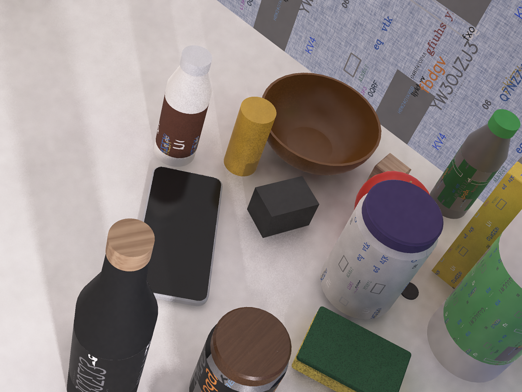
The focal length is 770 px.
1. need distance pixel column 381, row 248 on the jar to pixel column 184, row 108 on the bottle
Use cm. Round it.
24
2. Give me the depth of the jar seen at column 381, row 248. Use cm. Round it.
68
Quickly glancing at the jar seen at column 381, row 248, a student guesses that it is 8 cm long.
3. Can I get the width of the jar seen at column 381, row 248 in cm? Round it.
8
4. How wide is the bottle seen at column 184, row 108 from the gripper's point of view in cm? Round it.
5
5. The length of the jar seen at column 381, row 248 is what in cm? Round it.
15
